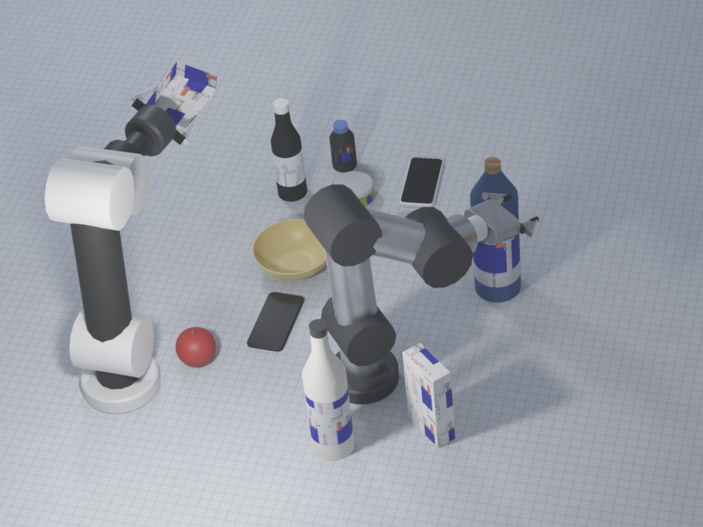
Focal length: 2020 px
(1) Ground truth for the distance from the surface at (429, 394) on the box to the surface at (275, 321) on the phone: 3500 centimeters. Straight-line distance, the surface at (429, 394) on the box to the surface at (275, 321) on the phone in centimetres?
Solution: That 3500 centimeters doesn't fit this picture. I'd estimate 45 centimeters.
